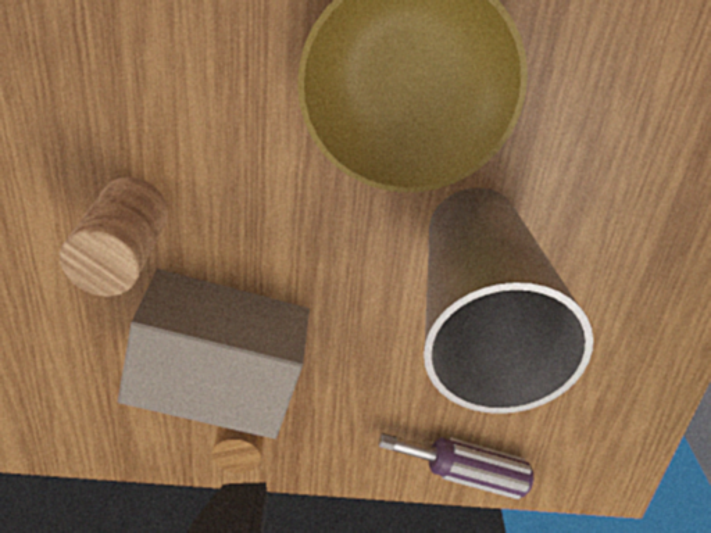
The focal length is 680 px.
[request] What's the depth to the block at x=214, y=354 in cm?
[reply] about 37.4 cm
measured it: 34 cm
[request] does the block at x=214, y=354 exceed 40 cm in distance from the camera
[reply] no
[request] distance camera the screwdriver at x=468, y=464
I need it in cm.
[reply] about 42.4 cm
